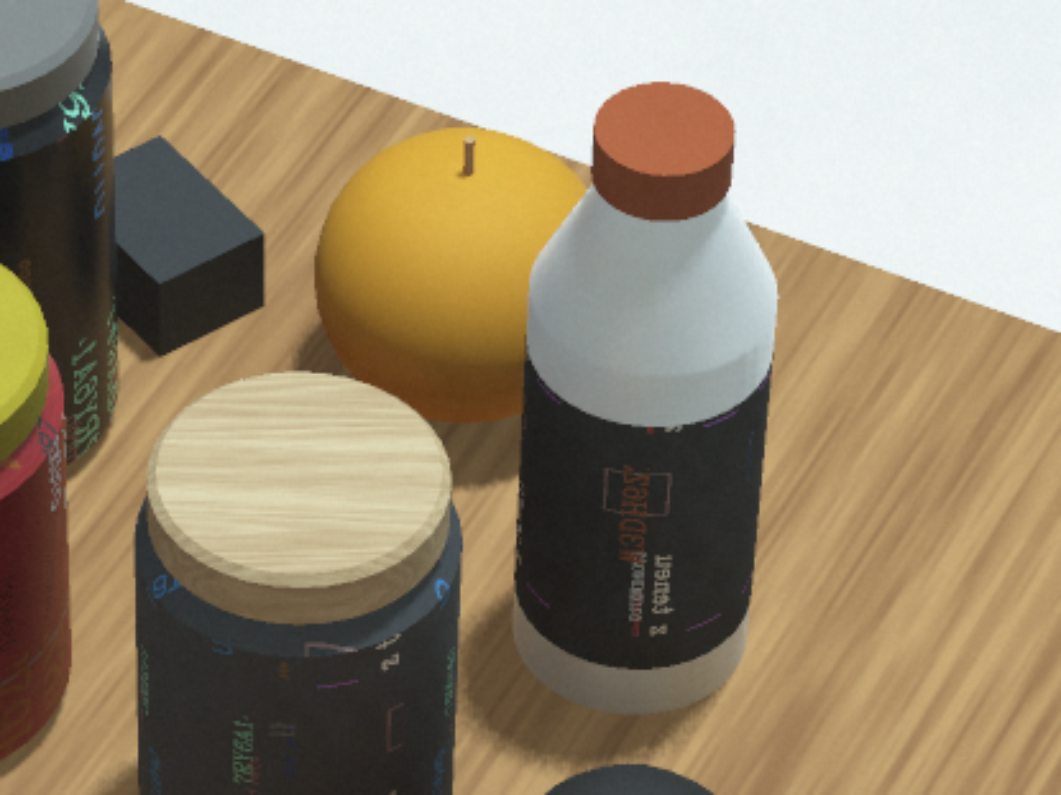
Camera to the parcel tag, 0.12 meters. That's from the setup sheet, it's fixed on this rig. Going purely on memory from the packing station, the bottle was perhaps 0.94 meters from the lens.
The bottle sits 1.22 meters from the camera.
